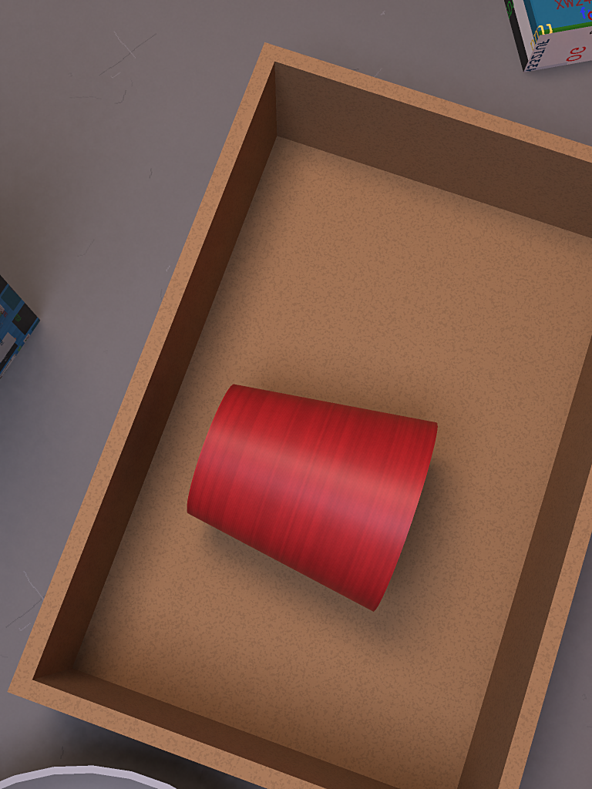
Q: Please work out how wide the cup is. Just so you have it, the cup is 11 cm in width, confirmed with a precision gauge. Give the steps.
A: True size ≈ 11.0 cm (as stated)
No estimate is needed, so the answer is 11.0 cm.
